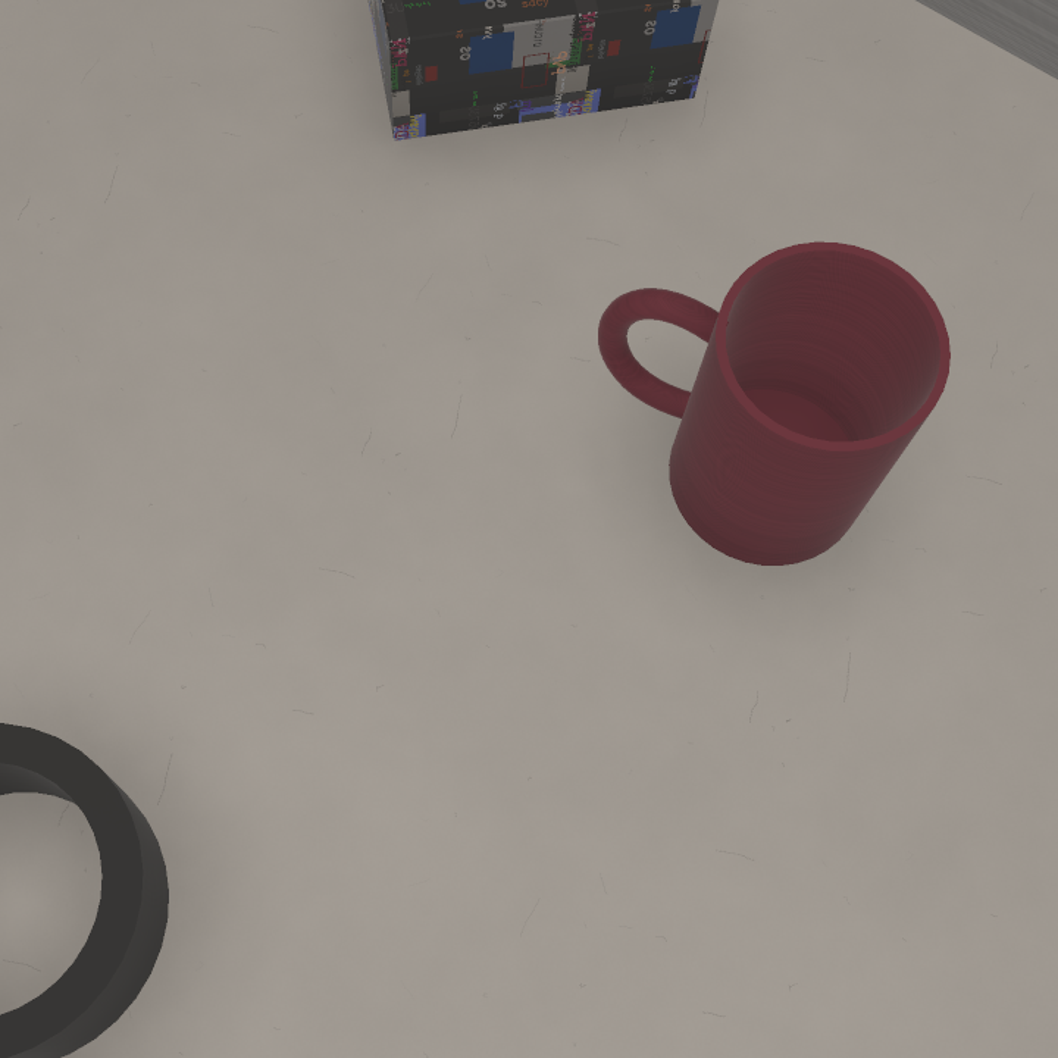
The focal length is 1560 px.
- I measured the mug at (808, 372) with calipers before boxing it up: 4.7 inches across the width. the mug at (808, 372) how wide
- 4.7 inches
